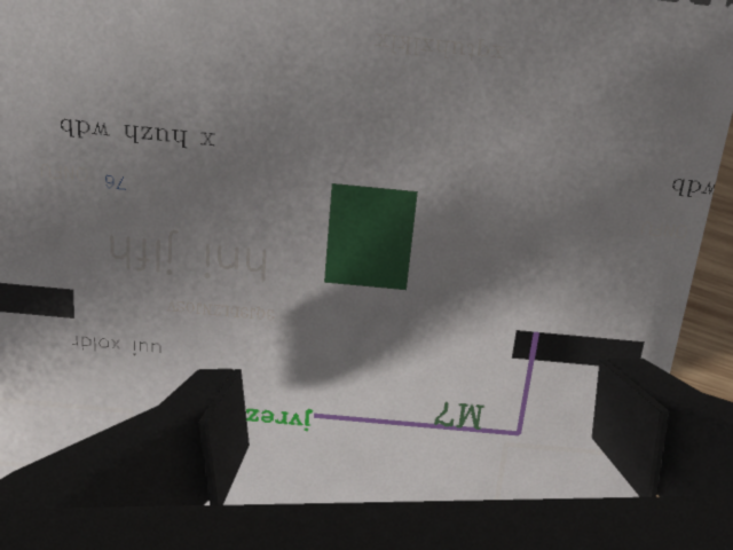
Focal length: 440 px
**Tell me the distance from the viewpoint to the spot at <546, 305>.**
12 cm.

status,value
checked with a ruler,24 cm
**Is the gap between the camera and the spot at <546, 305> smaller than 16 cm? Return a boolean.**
False

